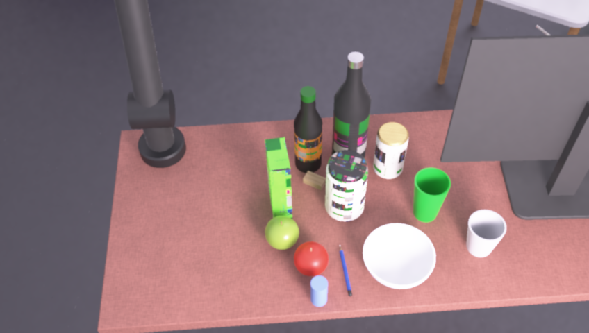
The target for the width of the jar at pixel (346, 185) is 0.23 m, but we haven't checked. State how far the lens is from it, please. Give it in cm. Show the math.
Real size: about 7.8 cm
Edges: (326, 183), (365, 187)
Apparent size = sqrt((365 - 326)^2 + (187 - 183)^2) = 39 px
Focal length: about 660 px
Distance from the camera = focal length * real size / apparent size = 660 * 7.8 / 39 = 132.0 cm
